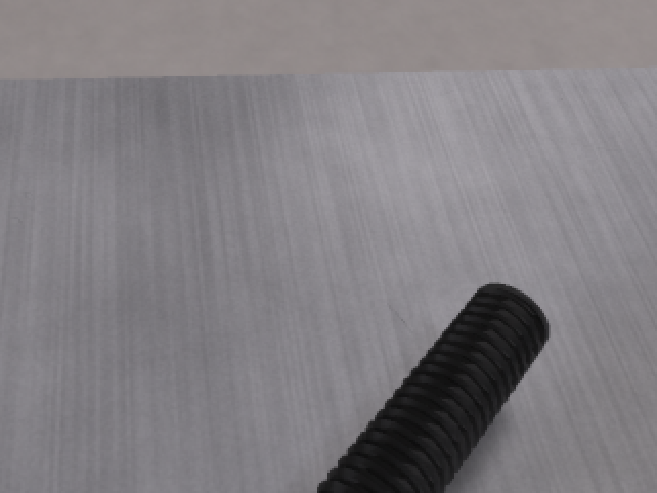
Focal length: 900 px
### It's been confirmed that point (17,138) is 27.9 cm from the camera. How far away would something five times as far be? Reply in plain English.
Going by the figure you gave, it's 139.5 cm.

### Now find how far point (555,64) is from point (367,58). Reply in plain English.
It comes to 54.2 cm.

